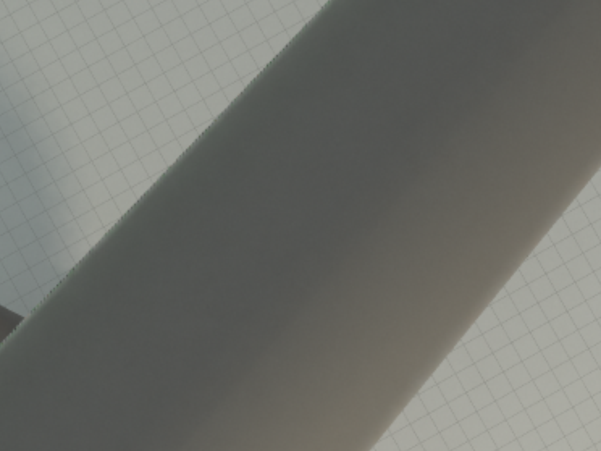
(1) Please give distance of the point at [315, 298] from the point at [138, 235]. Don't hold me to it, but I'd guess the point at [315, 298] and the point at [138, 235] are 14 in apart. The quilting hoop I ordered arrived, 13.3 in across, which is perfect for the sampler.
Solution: around 1.6 in
